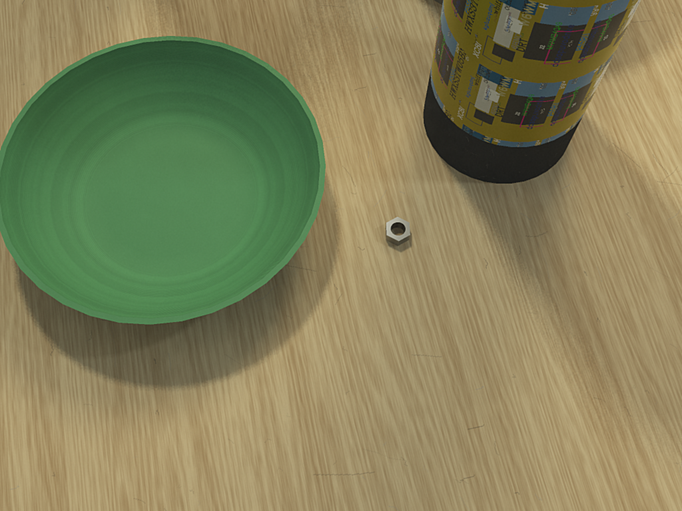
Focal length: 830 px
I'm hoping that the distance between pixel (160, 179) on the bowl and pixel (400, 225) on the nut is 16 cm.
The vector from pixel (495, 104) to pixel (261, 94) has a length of 13.6 cm.
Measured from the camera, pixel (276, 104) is 46.4 cm away.
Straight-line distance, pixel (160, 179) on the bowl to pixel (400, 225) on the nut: 13.7 cm.
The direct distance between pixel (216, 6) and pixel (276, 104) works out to 10.2 cm.
